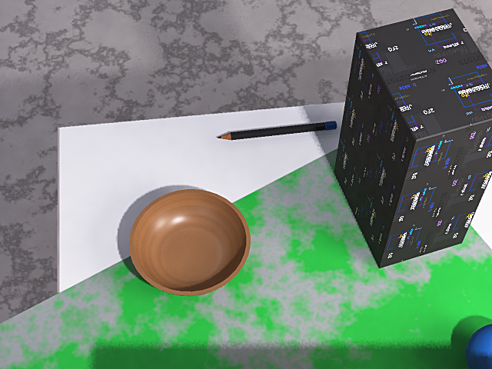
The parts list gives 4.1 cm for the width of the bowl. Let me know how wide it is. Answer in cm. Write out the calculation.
True size ≈ 4.1 cm (as stated)
So the width is 4.1 cm.
